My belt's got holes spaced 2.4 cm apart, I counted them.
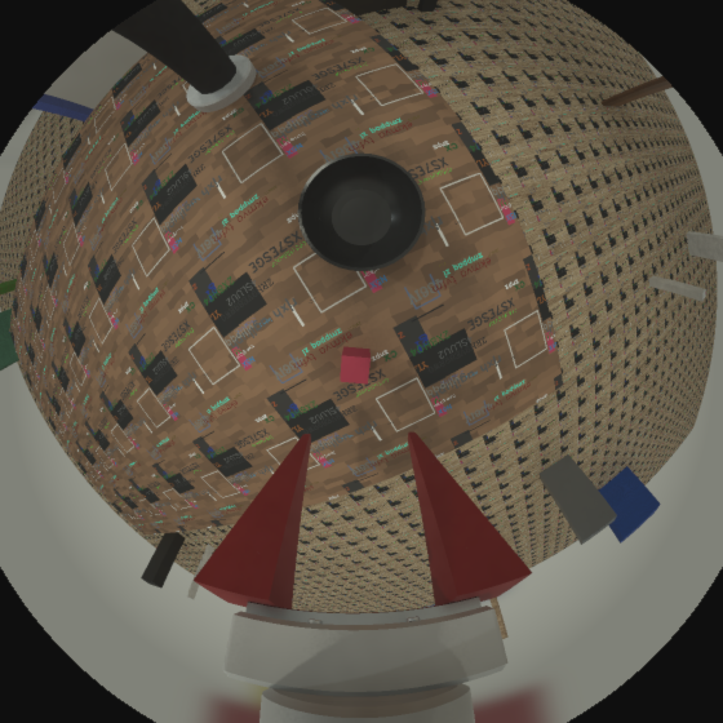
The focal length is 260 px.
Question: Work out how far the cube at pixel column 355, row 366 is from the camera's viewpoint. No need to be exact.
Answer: Close to 26 cm.

